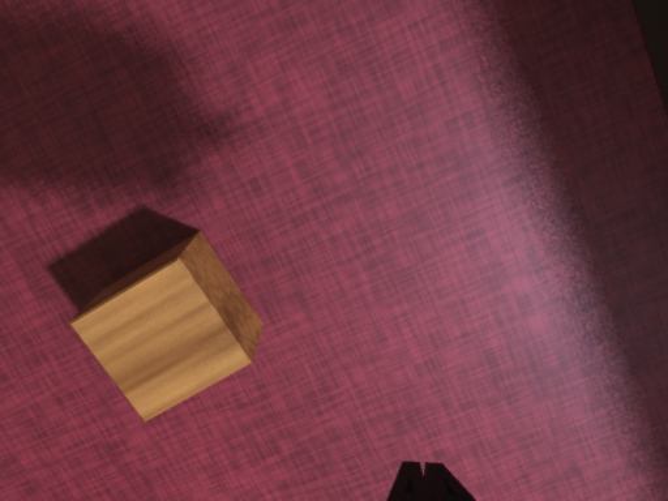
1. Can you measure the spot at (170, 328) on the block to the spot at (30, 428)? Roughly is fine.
The distance is about 0.09 metres.
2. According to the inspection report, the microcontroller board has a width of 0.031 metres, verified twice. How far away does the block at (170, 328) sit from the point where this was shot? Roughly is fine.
It's about 0.21 metres away.
